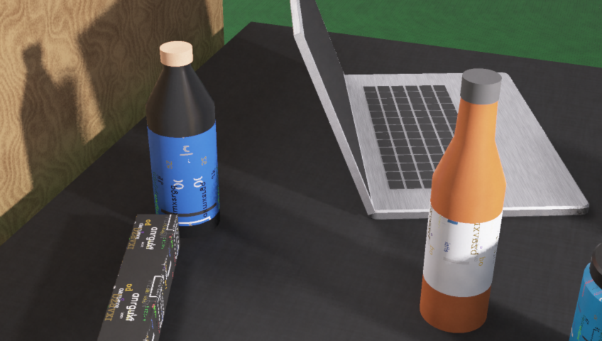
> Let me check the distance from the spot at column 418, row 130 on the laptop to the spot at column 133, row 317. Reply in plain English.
I get 47.4 centimetres.
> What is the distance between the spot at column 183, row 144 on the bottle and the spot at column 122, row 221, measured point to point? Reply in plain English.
The distance is about 13.5 centimetres.
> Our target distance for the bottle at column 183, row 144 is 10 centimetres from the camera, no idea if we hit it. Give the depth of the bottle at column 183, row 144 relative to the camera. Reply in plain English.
The bottle at column 183, row 144 sits about 81.5 centimetres away.
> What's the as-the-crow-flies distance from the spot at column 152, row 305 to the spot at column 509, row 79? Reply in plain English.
66.5 centimetres
